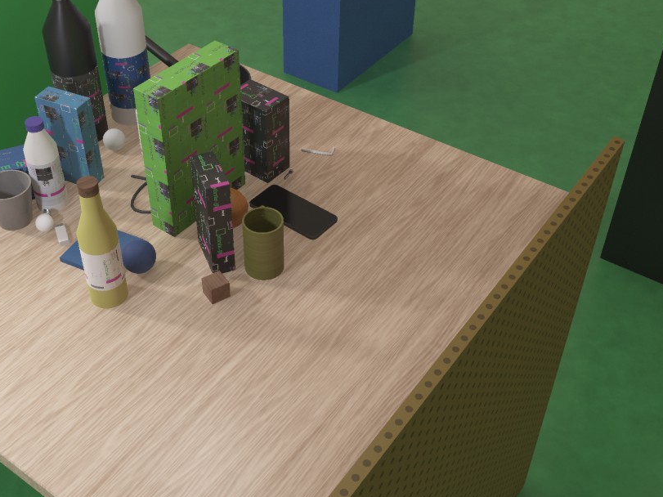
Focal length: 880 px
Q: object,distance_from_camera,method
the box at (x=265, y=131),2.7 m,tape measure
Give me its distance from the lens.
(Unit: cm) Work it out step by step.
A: Depth = 270.0 cm, as given
There's nothing to calculate: the depth is 270.0 cm.
